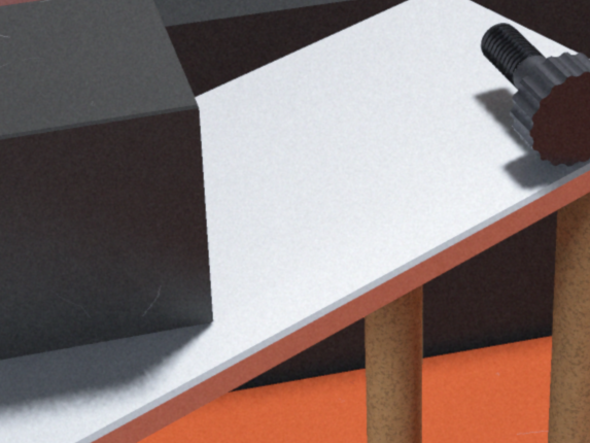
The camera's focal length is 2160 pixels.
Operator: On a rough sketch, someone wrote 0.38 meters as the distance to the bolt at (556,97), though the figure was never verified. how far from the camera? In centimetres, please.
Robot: 47.2 cm
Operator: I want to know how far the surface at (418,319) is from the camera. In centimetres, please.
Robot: 58.5 cm
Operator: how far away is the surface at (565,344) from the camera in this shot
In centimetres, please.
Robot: 52.2 cm
